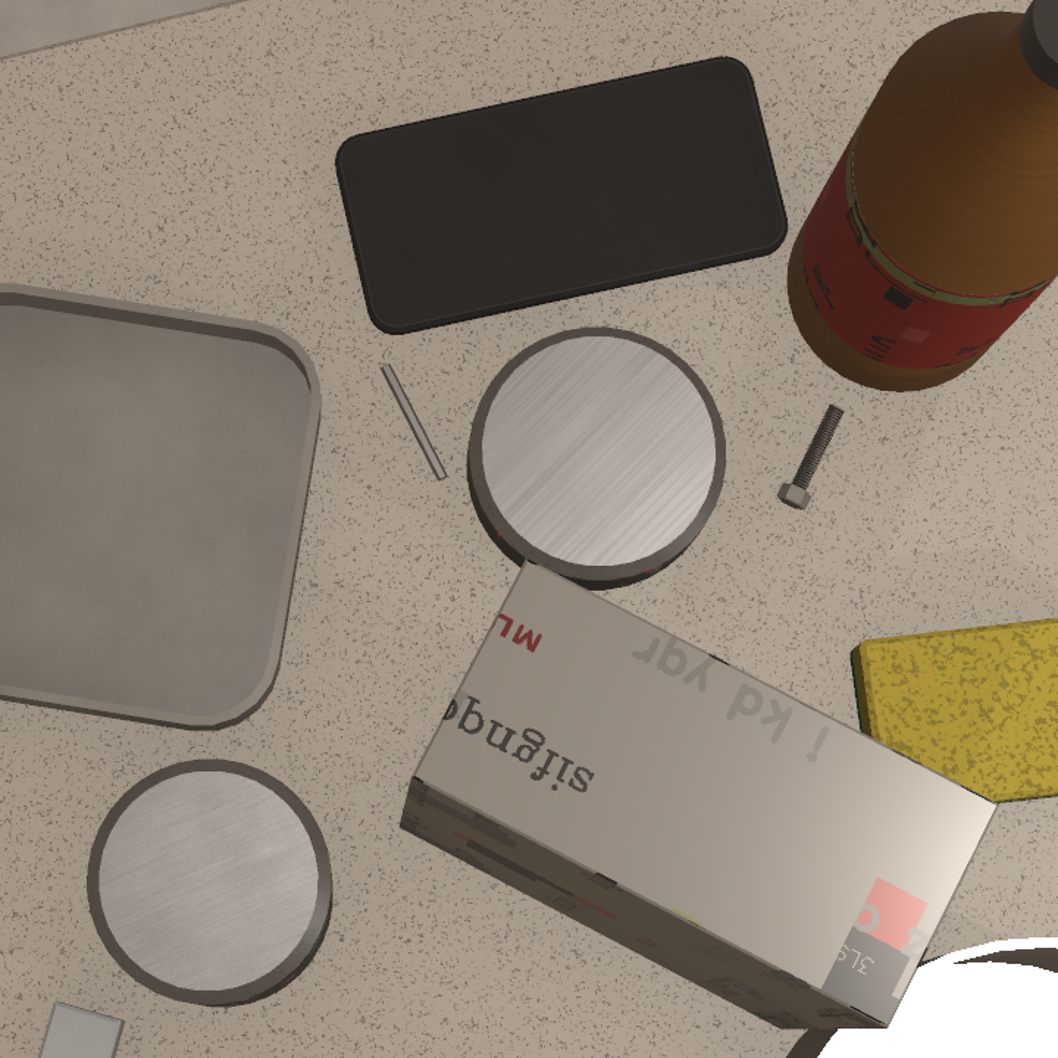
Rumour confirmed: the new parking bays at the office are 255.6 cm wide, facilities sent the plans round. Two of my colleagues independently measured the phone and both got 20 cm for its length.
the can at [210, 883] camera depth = 137 cm
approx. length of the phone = 20 cm
